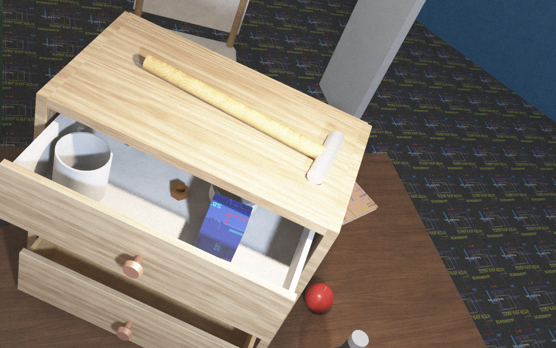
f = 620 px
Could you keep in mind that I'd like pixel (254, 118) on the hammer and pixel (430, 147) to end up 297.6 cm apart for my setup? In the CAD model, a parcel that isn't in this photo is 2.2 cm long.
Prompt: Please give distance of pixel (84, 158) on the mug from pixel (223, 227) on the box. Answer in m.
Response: approximately 0.253 metres

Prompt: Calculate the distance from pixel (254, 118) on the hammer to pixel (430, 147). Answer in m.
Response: approximately 2.486 metres

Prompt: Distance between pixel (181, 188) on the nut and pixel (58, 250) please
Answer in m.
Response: approximately 0.335 metres

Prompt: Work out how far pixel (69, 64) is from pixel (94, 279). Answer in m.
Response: approximately 0.431 metres

